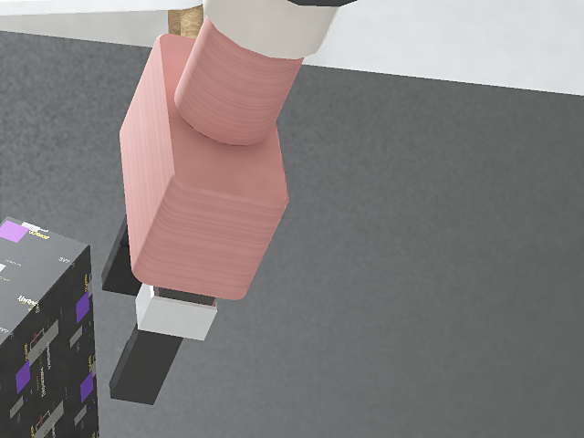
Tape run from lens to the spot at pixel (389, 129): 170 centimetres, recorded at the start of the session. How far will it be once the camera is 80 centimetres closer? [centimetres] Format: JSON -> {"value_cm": 90}
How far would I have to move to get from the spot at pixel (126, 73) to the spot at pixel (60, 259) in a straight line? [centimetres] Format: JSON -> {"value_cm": 51}
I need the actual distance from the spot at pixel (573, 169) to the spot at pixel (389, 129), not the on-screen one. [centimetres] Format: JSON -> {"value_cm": 14}
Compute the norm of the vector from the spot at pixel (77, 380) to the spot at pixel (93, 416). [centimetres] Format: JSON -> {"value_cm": 5}
